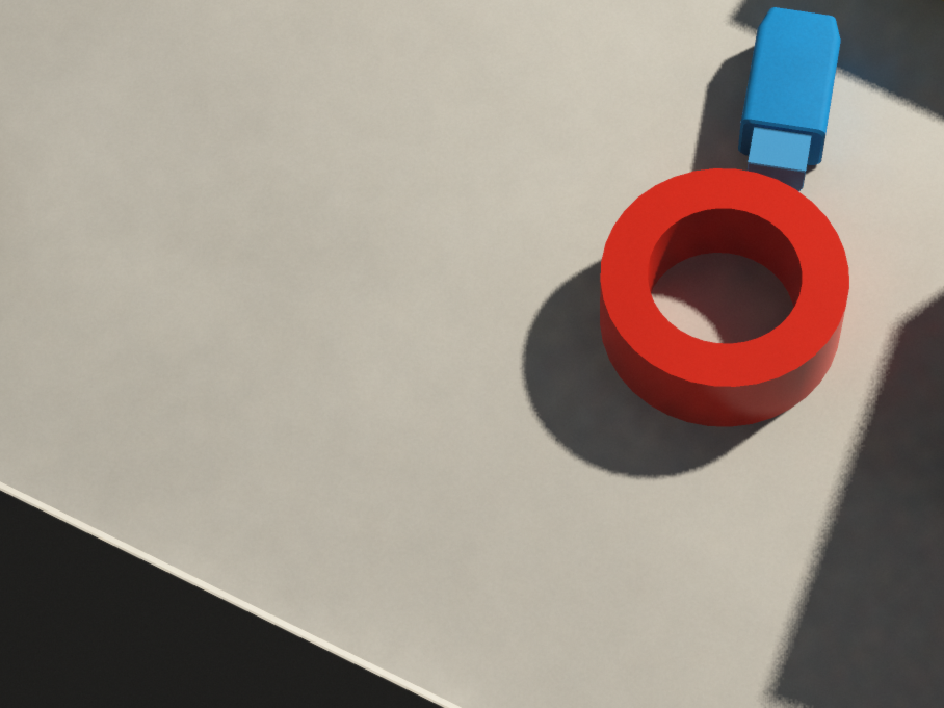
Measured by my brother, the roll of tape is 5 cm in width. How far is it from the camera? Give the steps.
True span = 5.0 cm (as stated)
Edges: (600, 297), (846, 297)
Apparent span = 846 - 600 = 246 px
Focal length ~ 2480 px
Depth = focal length * true span / apparent span = 2480 * 5.0 / 246 = 50.4 cm
